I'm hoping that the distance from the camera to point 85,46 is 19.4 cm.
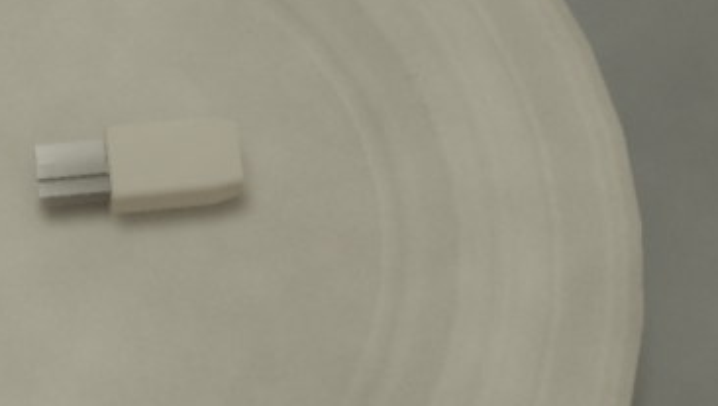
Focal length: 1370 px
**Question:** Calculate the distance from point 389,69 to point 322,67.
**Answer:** roughly 1.5 cm

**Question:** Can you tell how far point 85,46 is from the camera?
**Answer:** roughly 30.2 cm

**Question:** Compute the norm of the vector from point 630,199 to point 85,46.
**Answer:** roughly 12.3 cm

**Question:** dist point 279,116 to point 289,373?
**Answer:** roughly 5.8 cm

